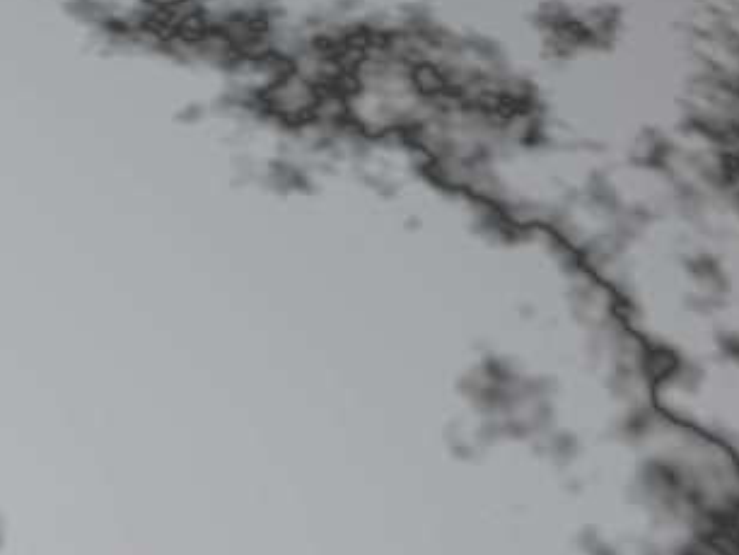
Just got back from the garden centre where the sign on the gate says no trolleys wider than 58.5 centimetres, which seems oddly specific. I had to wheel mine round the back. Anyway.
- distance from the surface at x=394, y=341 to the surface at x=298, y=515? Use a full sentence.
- Measured point to point, the surface at x=394, y=341 and the surface at x=298, y=515 are 3.6 centimetres apart.
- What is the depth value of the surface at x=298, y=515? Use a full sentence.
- Seen from the camera, the surface at x=298, y=515 lies at a depth of 16.9 centimetres.
